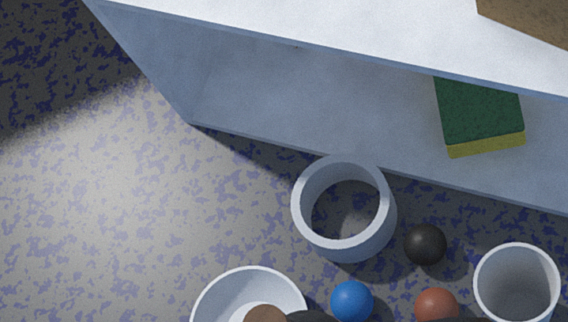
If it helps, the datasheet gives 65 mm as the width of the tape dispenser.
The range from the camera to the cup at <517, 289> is 911 mm.
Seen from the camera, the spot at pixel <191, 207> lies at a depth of 1032 mm.
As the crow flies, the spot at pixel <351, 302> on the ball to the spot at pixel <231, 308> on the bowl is 127 mm.
